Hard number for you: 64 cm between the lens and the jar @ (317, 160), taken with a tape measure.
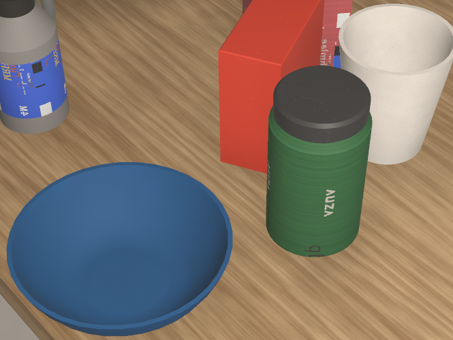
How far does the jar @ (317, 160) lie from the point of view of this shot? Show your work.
Distance from the camera ~ 64.0 cm (your figure)
There's nothing to calculate: the depth is 64.0 cm.
